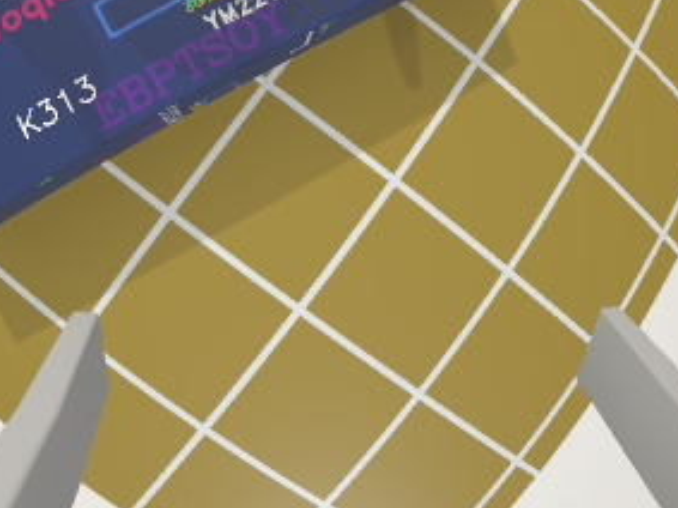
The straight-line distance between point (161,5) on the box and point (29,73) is 1.9 inches.
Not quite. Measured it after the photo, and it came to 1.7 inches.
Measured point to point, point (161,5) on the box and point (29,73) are 1.7 inches apart.
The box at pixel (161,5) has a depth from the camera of 5.7 inches.
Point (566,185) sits 7.8 inches from the camera.
